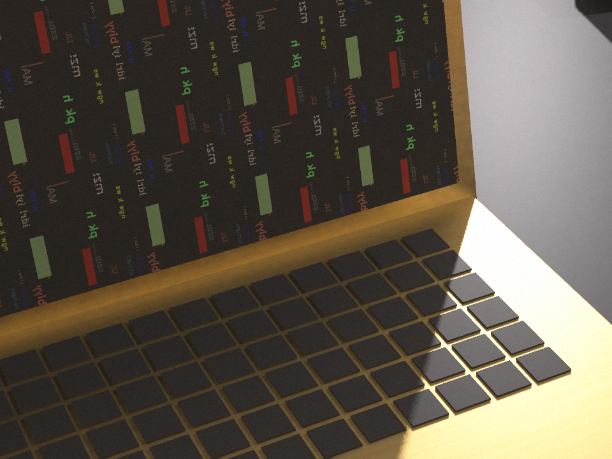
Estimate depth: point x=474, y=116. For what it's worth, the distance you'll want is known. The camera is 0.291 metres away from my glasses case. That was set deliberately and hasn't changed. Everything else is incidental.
0.739 metres.
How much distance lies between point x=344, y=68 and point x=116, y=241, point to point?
0.126 metres.
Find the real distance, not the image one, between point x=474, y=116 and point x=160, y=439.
0.299 metres.
